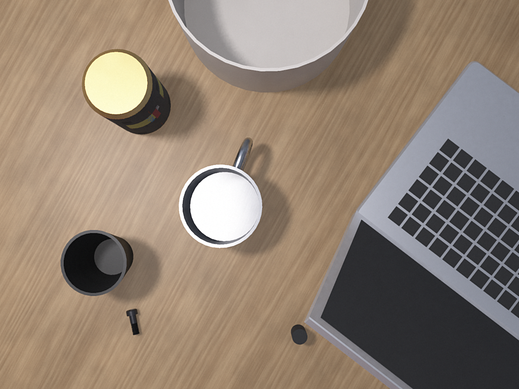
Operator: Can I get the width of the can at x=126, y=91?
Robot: roughly 2.4 inches
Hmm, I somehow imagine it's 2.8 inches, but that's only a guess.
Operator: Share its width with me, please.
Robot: roughly 2.4 inches
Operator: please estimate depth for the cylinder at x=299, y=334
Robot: roughly 24.9 inches
